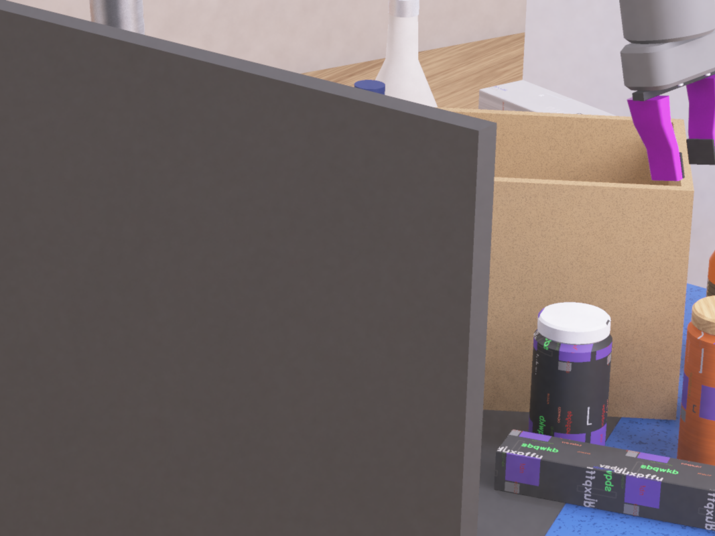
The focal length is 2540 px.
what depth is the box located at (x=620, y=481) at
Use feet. 6.9 ft
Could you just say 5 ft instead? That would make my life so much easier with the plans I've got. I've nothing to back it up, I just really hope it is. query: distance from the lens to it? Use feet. 6.9 ft
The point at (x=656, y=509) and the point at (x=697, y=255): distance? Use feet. 2.2 ft
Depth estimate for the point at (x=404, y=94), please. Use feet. 8.1 ft
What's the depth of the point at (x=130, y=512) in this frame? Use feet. 6 ft
